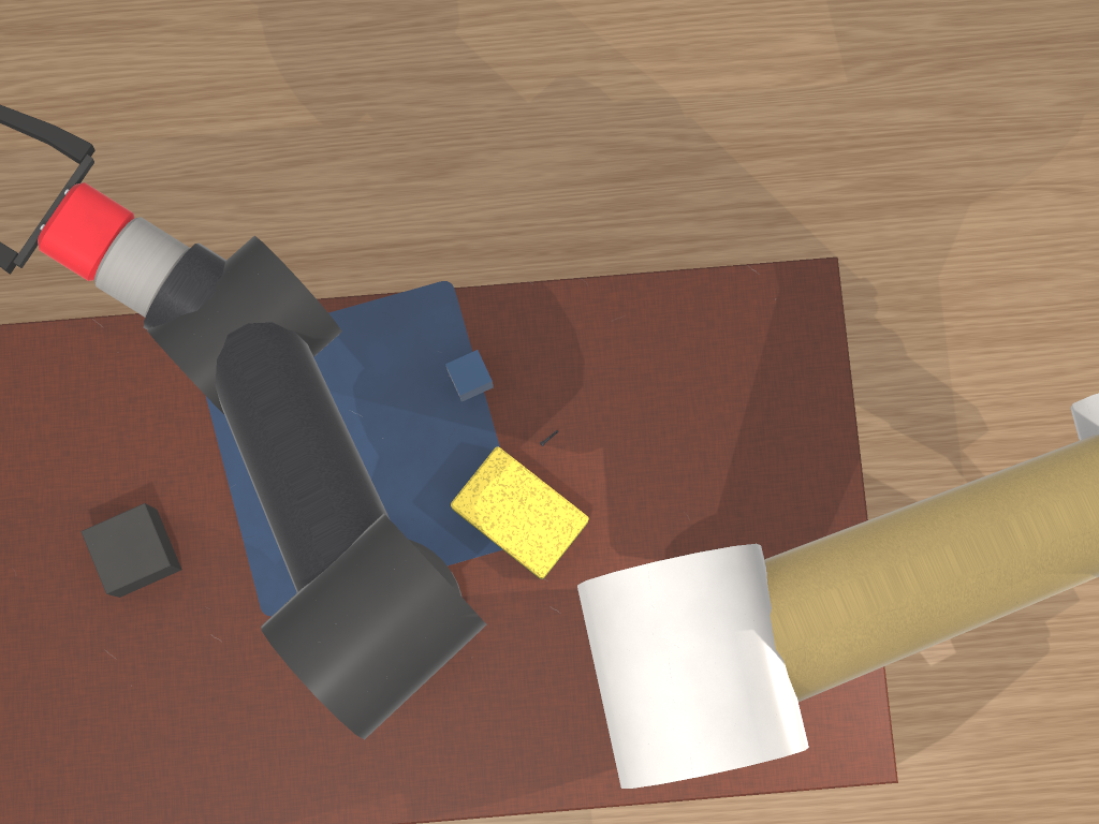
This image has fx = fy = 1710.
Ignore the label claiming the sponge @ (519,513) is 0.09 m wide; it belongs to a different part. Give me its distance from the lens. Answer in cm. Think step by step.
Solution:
Physical span ≈ 7.3 cm
Edges: (495, 543), (543, 482)
Span in pixels = √((543 - 495)² + (543 - 482)²) = 78 px
Depth = focal length · physical span / span in pixels = 1710 · 7.3 / 78 = 160.0 cm
